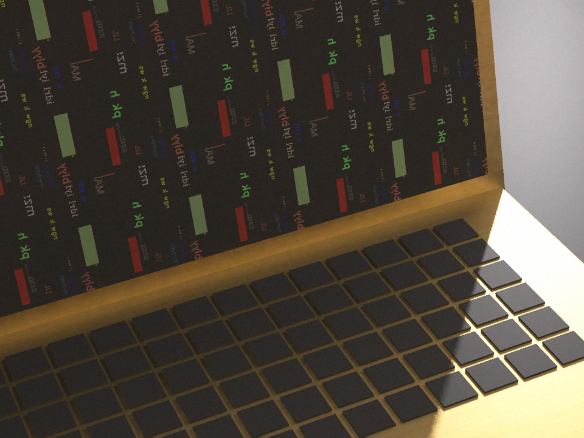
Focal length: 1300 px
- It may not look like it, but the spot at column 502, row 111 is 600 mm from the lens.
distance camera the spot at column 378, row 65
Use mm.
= 492
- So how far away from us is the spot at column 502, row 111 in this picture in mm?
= 600
